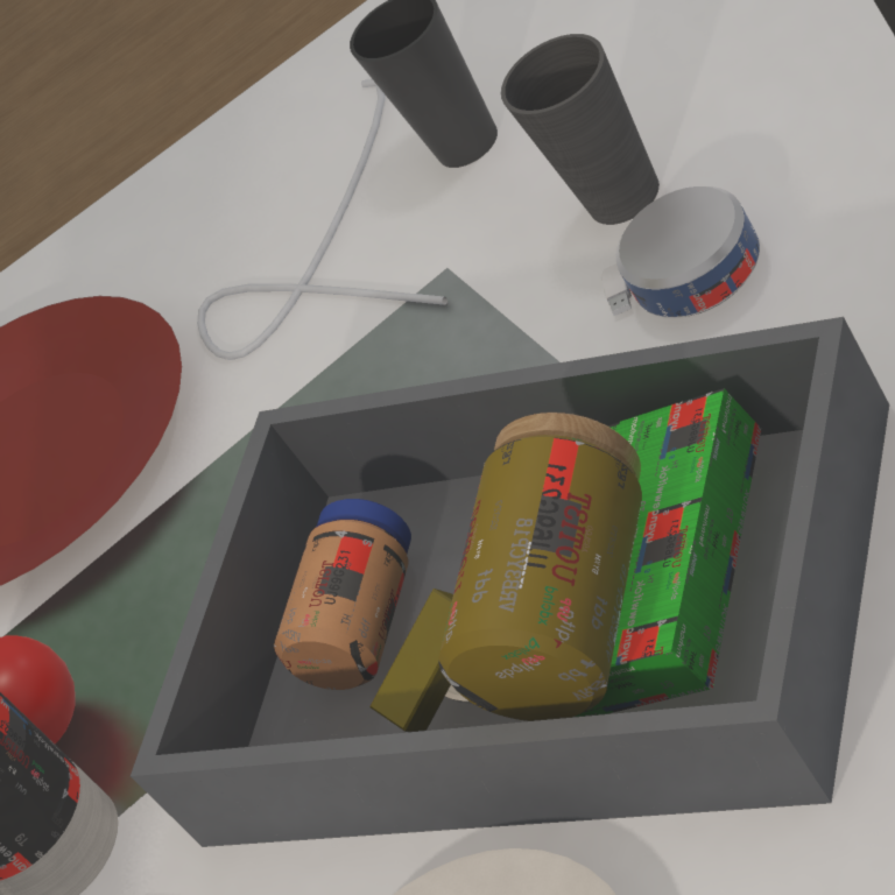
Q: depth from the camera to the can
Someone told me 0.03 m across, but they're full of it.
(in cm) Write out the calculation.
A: Physical size ~ 8.3 cm
Edges: (628, 287), (746, 216)
Apparent size = sqrt((746 - 628)**2 + (287 - 216)**2) = 138 px
Focal length ~ 2420 px
Distance = focal length * physical size / apparent size = 2420 * 8.3 / 138 = 145.6 cm
